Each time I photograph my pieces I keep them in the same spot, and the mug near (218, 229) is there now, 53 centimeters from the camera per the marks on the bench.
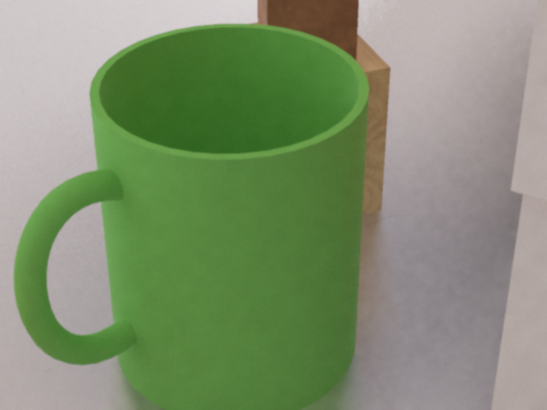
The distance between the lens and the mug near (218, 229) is 53 centimeters.
